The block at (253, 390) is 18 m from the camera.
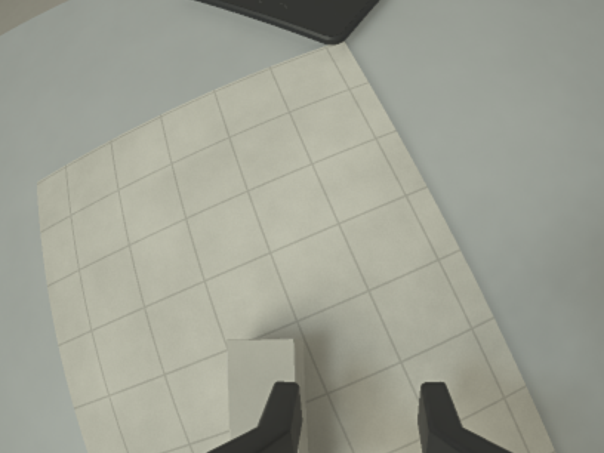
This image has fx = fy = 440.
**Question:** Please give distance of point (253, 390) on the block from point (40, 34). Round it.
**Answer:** 37 cm.

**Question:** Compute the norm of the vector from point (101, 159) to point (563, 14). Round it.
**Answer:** 34 cm.

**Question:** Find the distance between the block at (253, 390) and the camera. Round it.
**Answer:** That 18 m doesn't fit this picture. I'd estimate 18 cm.

